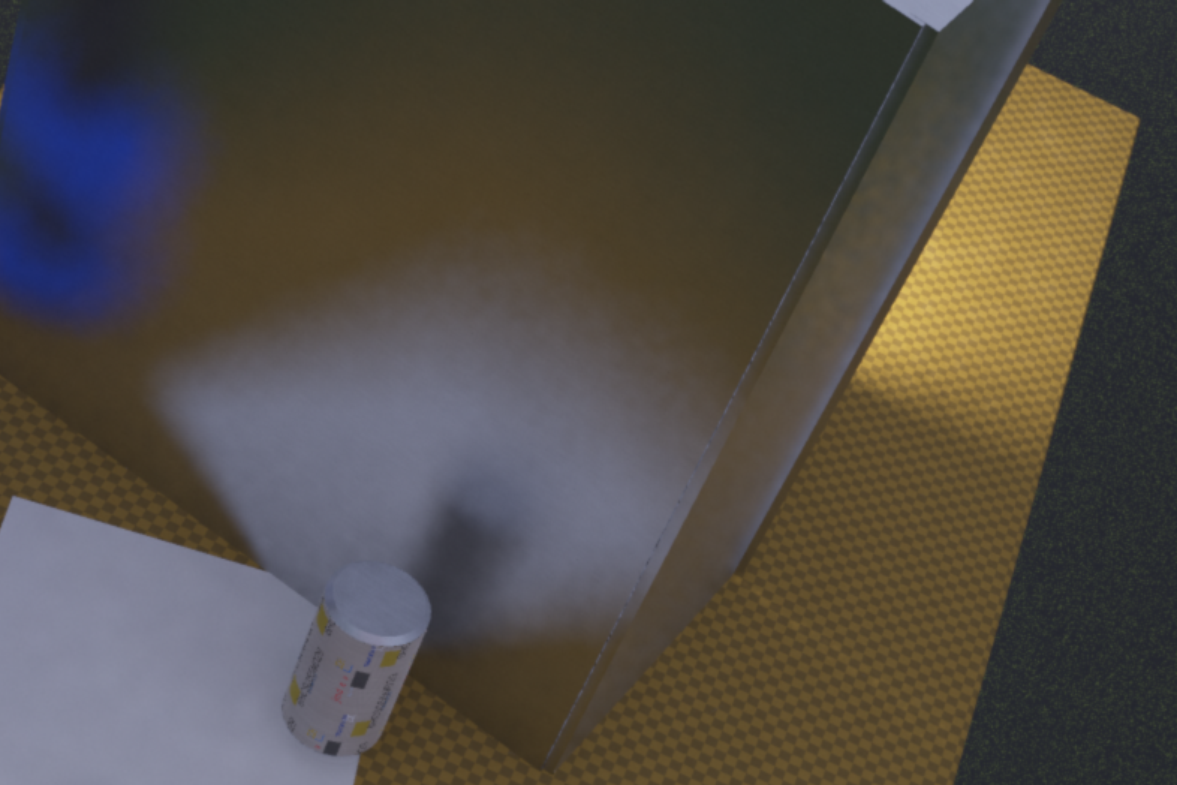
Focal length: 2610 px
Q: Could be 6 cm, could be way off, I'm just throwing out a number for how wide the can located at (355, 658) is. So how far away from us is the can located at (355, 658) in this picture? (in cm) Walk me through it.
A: Physical size ≈ 6.3 cm
Edge pixels: (306, 640), (404, 677)
Size in pixels = sqrt((404 - 306)^2 + (677 - 640)^2) = 105 px
Depth = focal length * physical size / size in pixels = 2610 * 6.3 / 105 = 156.6 cm
